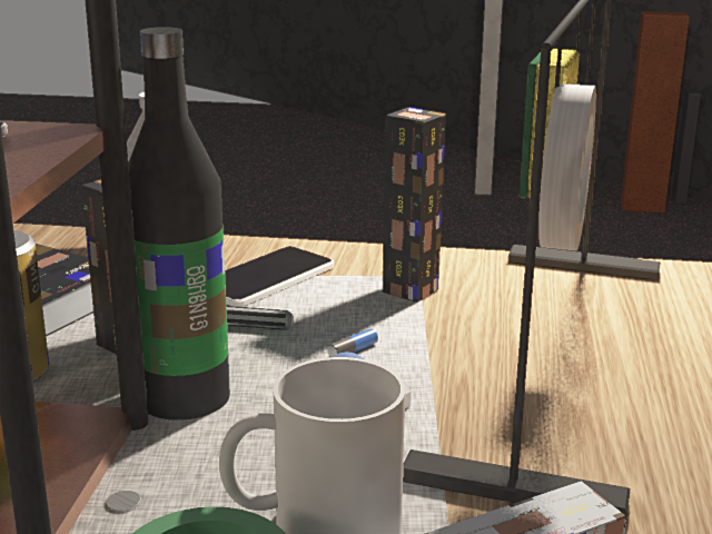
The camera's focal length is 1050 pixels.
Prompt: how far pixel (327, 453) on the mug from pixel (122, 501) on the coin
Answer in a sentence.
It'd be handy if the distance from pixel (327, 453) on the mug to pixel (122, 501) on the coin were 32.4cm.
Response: The segment joining pixel (327, 453) on the mug and pixel (122, 501) on the coin has a length of 17.7cm.

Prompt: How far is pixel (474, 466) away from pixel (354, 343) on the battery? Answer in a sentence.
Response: Measured in 3D, the distance from pixel (354, 343) on the battery to pixel (474, 466) is 21.7cm.

